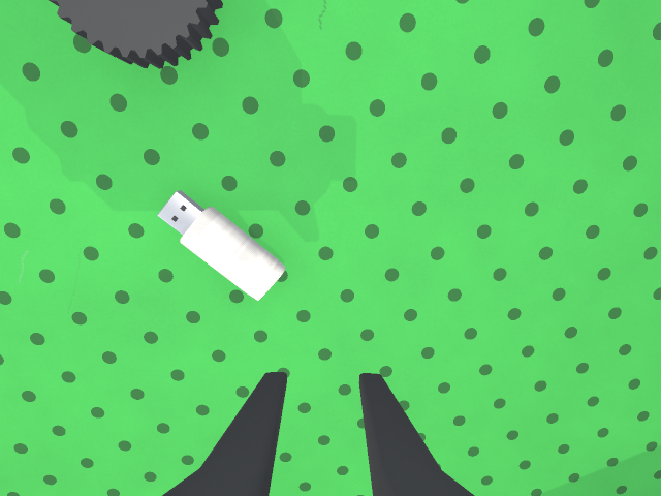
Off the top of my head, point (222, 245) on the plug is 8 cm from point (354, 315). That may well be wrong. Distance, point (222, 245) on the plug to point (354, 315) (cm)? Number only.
6
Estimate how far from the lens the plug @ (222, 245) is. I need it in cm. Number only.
12
